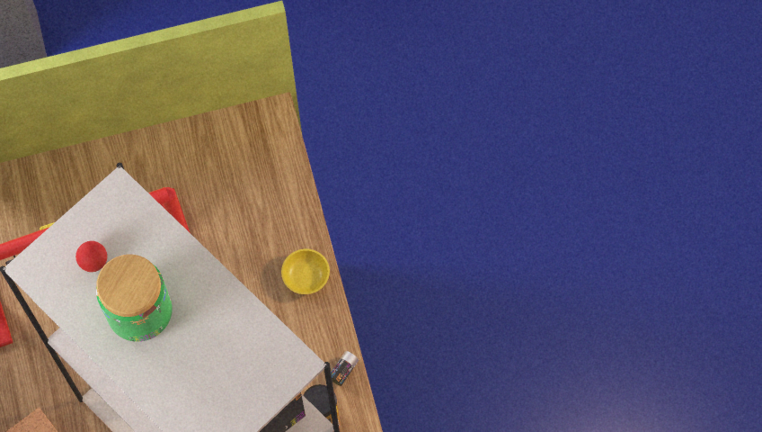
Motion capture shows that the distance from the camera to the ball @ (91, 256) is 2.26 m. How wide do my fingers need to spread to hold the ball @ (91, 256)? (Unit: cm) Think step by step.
Distance = 226.0 cm (given)
Endpoints: (75, 256), (107, 256)
Span in pixels = 107 - 75 = 32 px
Focal length ≈ 1860 px
True span = distance · span in pixels / focal length = 226.0 · 32 / 1860 = 3.9 cm
